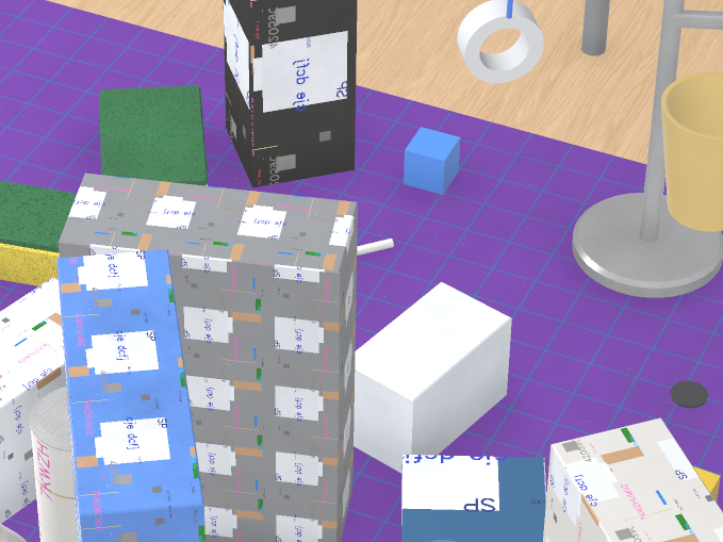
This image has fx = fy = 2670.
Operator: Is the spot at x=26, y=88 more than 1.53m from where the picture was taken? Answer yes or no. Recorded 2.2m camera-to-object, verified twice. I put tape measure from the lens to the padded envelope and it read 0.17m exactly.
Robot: yes
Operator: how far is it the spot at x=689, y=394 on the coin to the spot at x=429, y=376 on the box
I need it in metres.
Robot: 0.21m
